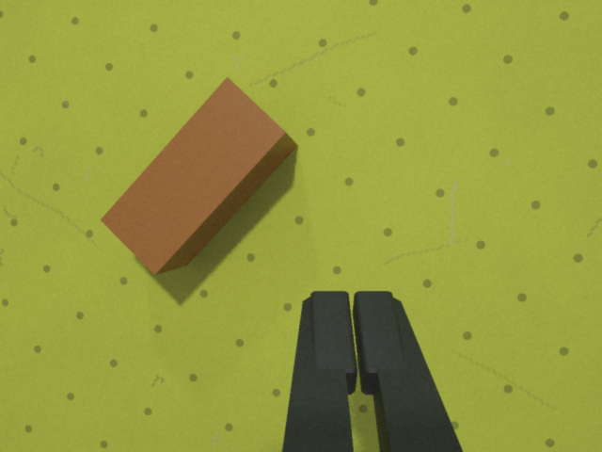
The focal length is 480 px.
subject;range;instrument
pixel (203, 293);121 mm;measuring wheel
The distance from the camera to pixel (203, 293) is 121 mm.
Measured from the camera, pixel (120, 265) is 124 mm away.
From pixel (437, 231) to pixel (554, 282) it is 29 mm.
